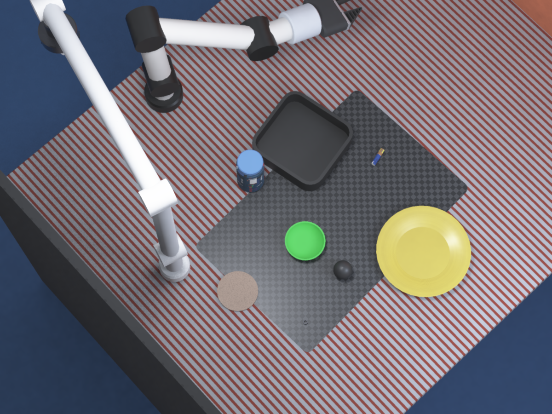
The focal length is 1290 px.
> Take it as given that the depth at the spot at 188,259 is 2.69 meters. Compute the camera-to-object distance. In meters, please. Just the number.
2.69
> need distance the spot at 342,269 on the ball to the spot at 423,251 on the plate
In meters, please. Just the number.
0.18
